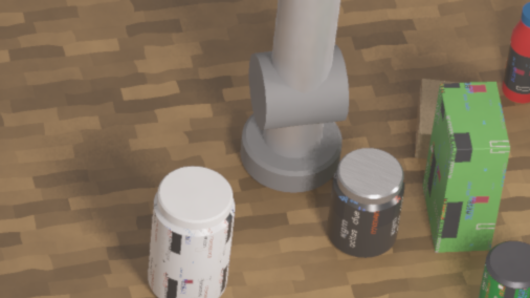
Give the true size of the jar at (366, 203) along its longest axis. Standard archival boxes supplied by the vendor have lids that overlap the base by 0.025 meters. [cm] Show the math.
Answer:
Depth: about 386.5 cm
Opposite edges: (357, 256), (374, 149)
Size in pixels = sqrt((374 - 357)^2 + (256 - 149)^2) = 108 px
Focal length: about 3530 px
Actual size = depth * size in pixels / focal length = 386.5 * 108 / 3530 = 11.8 cm
